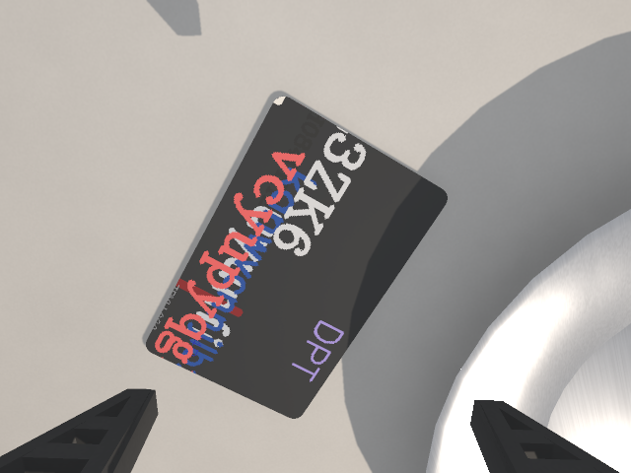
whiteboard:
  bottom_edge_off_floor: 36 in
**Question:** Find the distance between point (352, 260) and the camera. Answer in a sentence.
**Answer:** It's about 5.3 in away.

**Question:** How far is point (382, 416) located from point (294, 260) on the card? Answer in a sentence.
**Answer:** It's about 2.4 in.

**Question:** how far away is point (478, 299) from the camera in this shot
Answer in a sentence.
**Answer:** It's 5.5 in away.

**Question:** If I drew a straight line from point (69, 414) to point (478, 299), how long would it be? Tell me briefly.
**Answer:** Roughly 5.2 in in a straight line.

